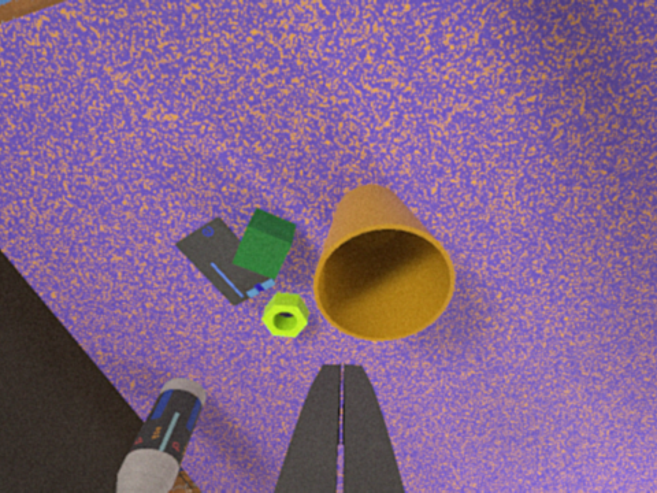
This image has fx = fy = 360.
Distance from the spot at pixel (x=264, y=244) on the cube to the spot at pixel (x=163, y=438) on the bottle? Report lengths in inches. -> 9.1 inches
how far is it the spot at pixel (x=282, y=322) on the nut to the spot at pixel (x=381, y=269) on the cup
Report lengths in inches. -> 5 inches
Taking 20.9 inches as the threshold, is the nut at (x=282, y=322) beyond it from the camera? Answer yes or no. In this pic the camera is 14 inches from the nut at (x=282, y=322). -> no
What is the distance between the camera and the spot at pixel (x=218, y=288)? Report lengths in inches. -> 13.6 inches
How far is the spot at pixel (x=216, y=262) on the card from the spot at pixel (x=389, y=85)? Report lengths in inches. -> 8.3 inches
